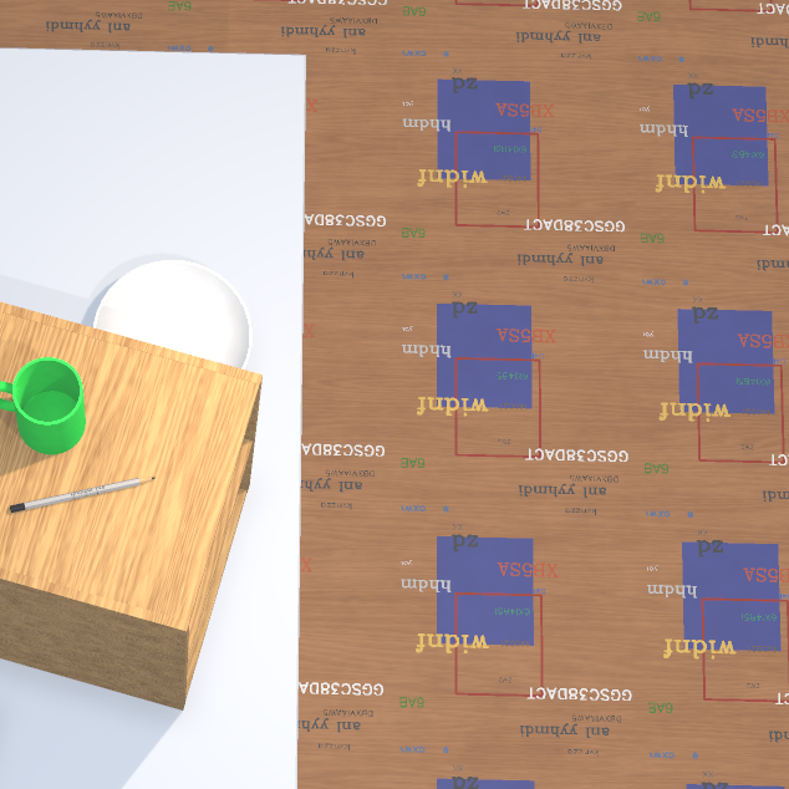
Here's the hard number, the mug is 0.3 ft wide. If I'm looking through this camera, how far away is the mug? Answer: Depth: 9.2 ft.
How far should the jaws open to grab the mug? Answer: 0.3 ft wide.
